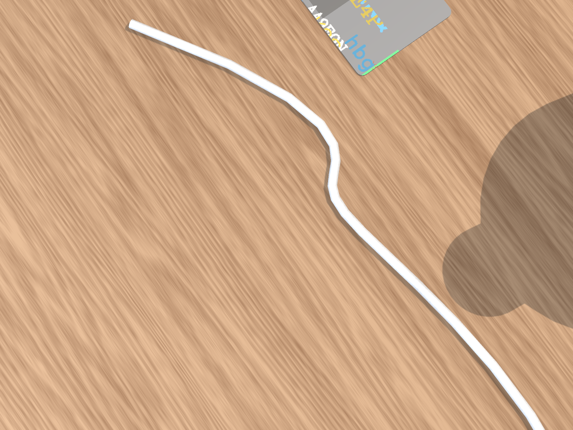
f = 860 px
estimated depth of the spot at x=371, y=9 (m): 0.401
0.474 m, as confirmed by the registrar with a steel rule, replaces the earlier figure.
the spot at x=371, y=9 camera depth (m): 0.474
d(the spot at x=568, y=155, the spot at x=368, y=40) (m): 0.124
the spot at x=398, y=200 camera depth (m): 0.458
